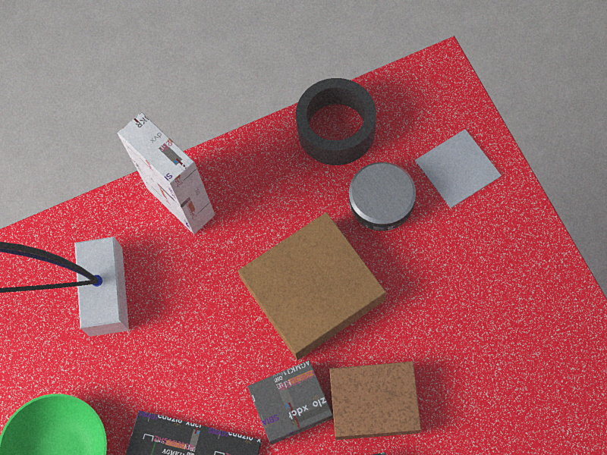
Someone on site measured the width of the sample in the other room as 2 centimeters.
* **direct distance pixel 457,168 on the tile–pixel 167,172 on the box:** 39 centimeters
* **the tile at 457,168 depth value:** 129 centimeters
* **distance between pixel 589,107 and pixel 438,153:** 109 centimeters
